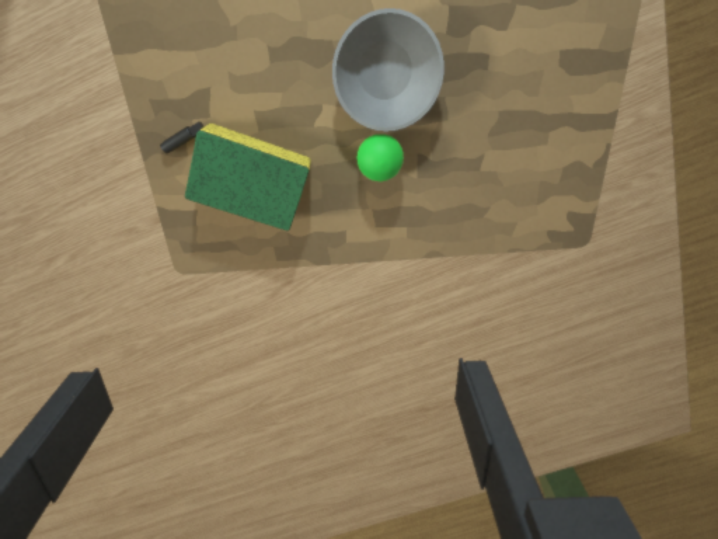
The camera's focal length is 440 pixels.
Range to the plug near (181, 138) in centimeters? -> 40.2
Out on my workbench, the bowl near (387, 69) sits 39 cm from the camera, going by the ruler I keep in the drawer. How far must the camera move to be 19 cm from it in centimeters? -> 20
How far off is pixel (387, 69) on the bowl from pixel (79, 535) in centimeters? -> 80.2
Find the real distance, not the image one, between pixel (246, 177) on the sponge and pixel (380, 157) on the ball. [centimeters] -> 12.1
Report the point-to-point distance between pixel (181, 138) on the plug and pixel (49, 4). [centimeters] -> 13.8
